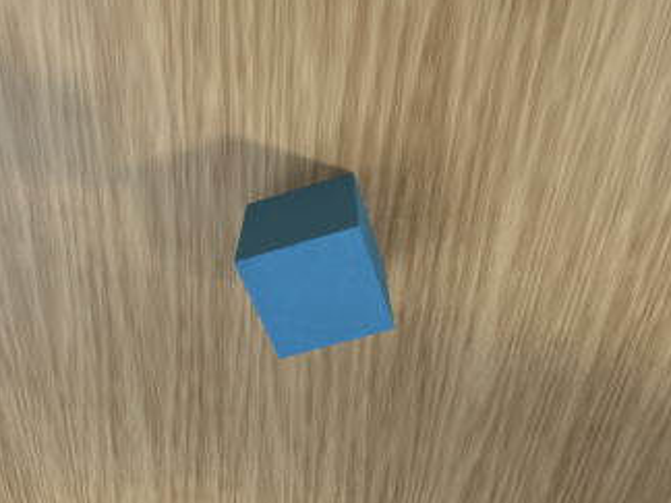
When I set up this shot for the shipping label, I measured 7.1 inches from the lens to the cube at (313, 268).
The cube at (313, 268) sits 7.1 inches from the camera.
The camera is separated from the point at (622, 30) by 7.3 inches.
